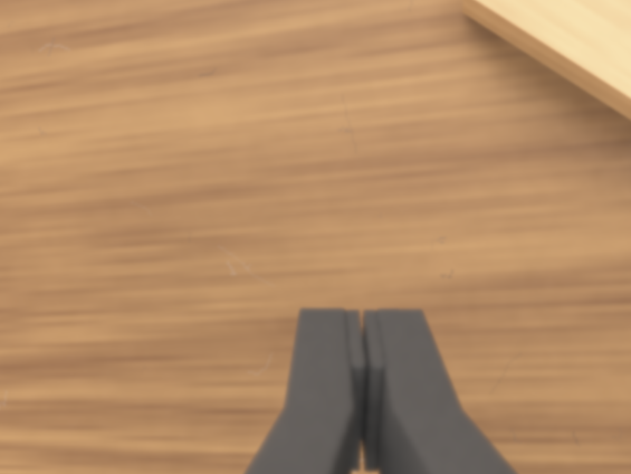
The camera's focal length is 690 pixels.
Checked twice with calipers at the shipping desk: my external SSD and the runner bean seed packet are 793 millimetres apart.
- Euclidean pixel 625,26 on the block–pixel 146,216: 135 millimetres
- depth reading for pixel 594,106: 177 millimetres
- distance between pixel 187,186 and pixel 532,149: 96 millimetres
